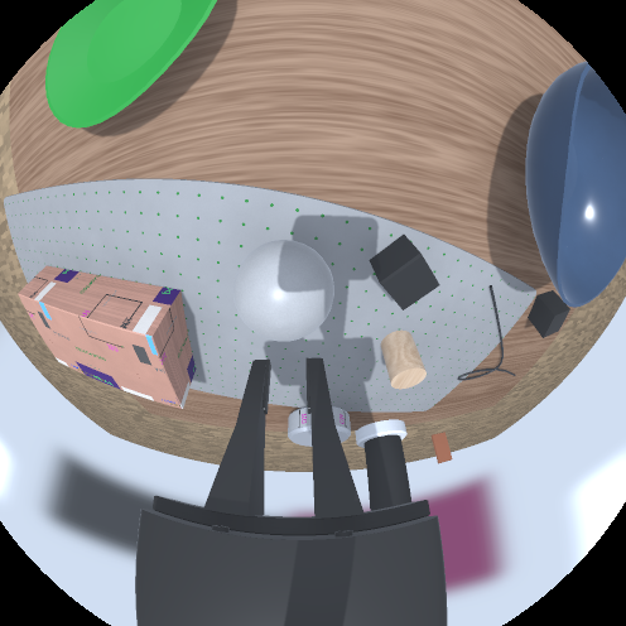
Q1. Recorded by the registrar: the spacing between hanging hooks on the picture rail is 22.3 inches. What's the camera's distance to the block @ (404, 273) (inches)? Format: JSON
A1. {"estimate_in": 4.8}

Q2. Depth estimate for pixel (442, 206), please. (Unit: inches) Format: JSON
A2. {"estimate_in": 4.9}

